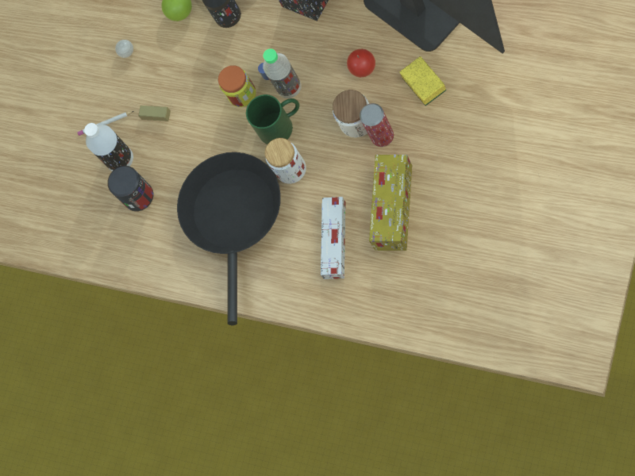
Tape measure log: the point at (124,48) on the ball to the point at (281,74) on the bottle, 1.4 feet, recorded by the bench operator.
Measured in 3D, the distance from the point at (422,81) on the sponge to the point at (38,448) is 5.1 feet.
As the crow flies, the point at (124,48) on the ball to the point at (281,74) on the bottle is 1.4 feet.
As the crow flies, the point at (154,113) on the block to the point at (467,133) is 2.3 feet.
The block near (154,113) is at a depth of 11.4 feet.
